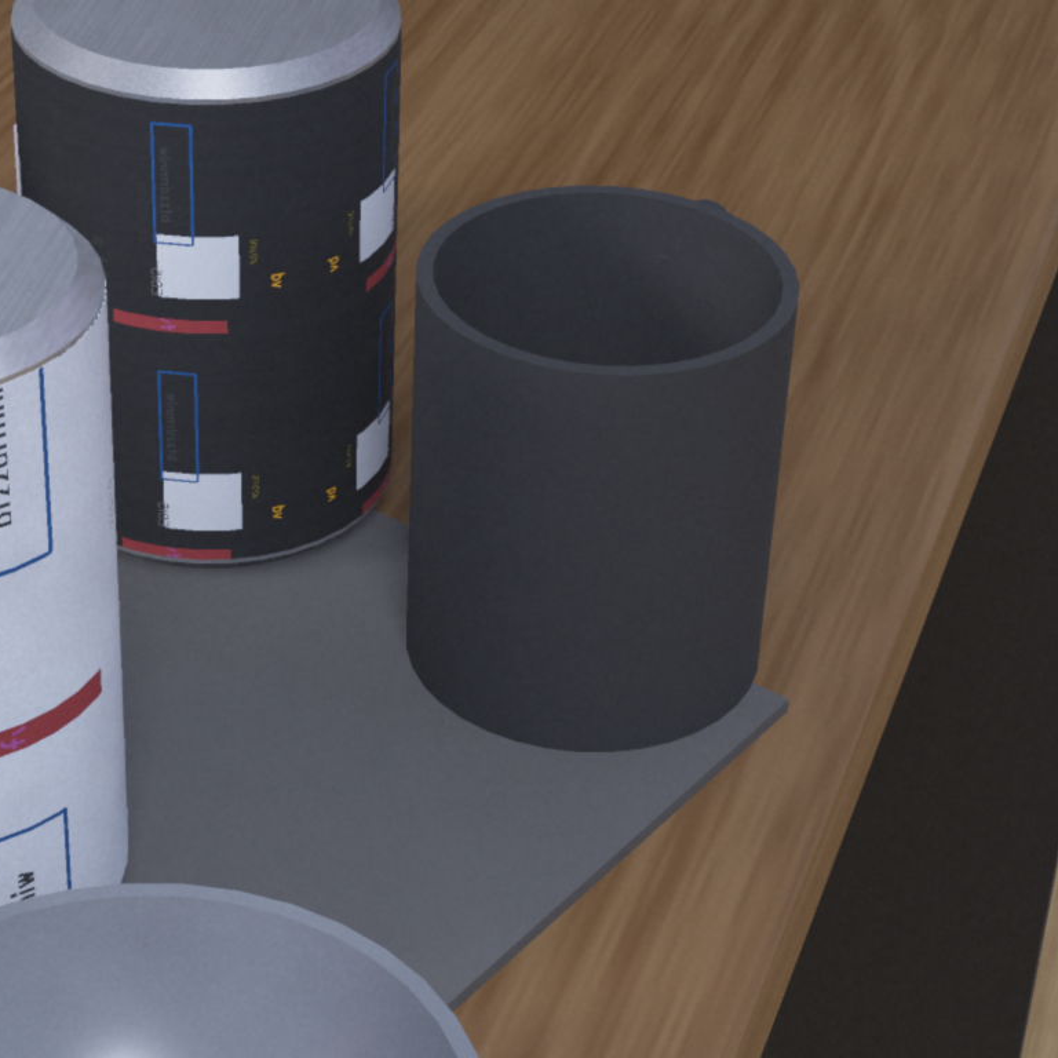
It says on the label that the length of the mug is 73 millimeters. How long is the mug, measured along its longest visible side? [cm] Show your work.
True span = 7.3 cm (as stated)
No estimate is needed, so the answer is 7.3 cm.
